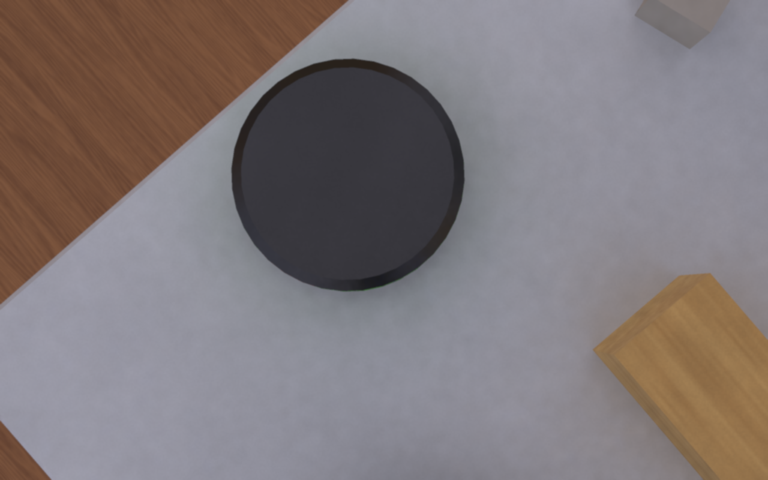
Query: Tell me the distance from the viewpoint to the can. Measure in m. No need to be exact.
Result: 0.46 meters
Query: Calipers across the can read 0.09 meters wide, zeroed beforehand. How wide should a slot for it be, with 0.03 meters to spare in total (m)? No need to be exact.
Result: 0.12 meters
